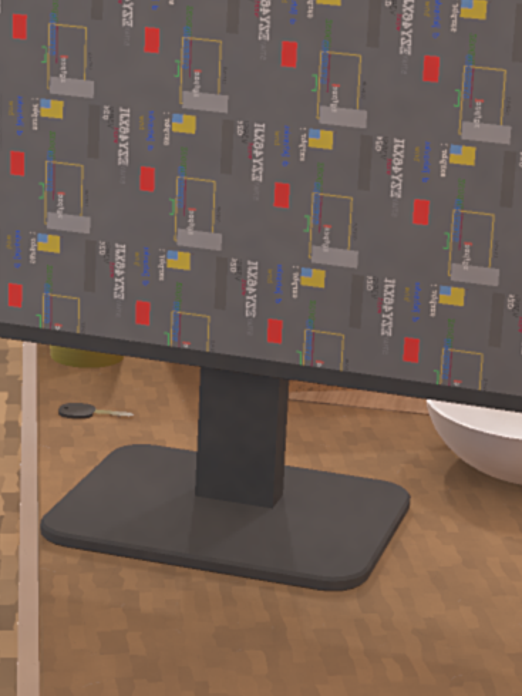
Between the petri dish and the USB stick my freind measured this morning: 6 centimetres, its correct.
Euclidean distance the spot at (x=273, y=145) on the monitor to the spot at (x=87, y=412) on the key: 35 centimetres
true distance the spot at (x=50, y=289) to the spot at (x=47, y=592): 21 centimetres
